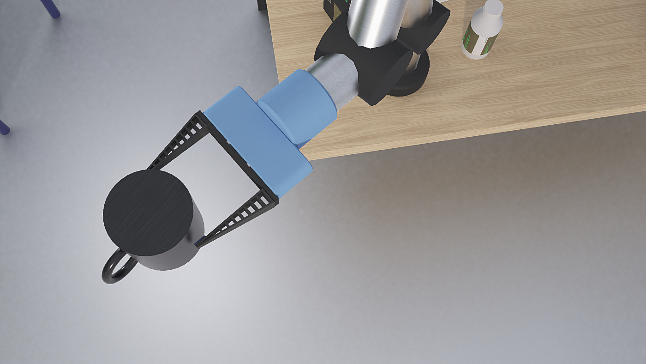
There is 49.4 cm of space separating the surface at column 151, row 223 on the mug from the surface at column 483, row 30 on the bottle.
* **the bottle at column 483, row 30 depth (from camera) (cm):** 81.1
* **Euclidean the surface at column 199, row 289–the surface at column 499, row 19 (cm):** 77.5
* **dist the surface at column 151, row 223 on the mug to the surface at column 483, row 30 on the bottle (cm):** 49.4
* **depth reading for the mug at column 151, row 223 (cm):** 49.6
